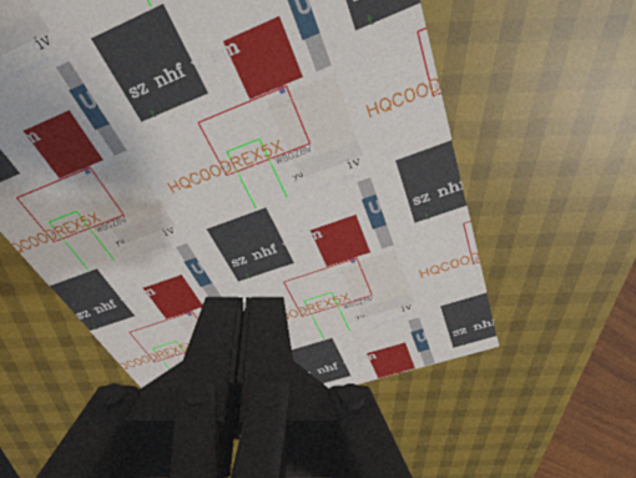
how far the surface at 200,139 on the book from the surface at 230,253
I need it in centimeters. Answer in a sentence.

Going straight from the surface at 200,139 on the book to the surface at 230,253 covers 4.2 cm.

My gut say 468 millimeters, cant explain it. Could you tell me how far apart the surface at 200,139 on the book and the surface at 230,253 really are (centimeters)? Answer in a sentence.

Taking depth into account, the surface at 200,139 on the book and the surface at 230,253 are 4.2 cm apart.

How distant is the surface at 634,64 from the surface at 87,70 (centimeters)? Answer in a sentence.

The 3D distance between the surface at 87,70 and the surface at 634,64 comes to 15.7 cm.

